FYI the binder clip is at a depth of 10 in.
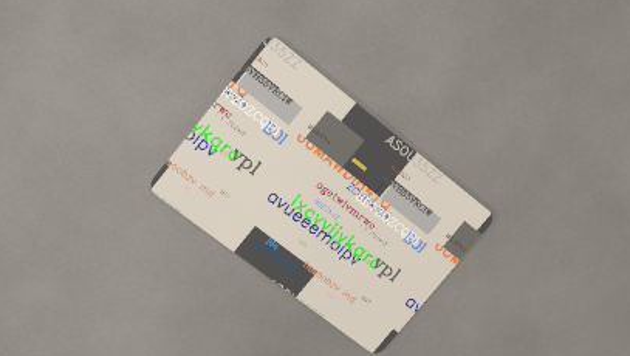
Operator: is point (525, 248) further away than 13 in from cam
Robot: No
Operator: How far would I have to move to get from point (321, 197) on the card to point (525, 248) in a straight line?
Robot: ~2.5 in
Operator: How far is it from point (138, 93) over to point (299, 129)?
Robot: ~1.8 in
